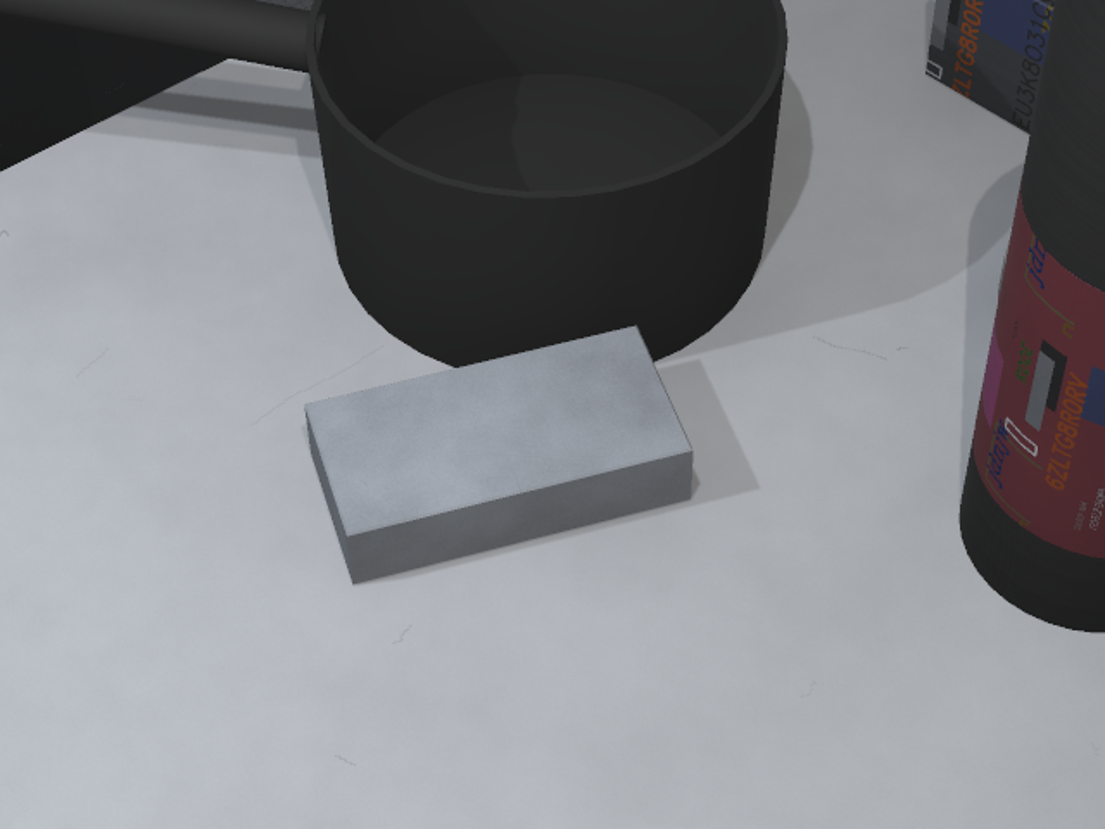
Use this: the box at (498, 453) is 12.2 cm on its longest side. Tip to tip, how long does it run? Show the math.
True span = 12.2 cm (given)
Answer: 12.2 cm
